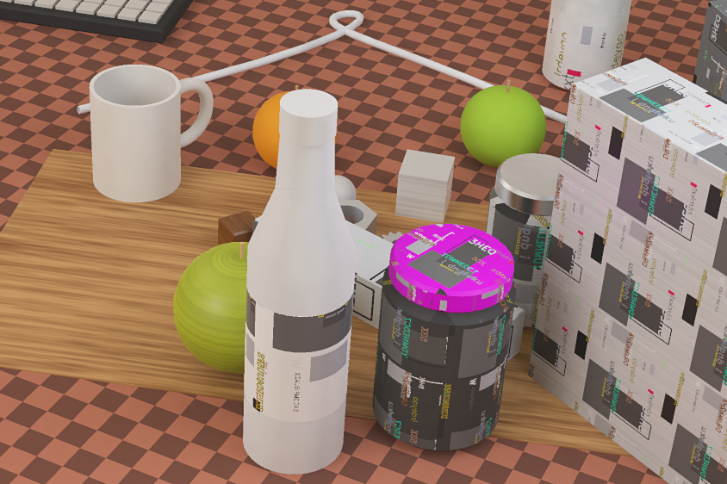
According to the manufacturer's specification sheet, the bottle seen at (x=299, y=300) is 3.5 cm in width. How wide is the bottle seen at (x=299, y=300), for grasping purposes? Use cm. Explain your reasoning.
Actual span ≈ 3.5 cm (as stated)
So the width is 3.5 cm.
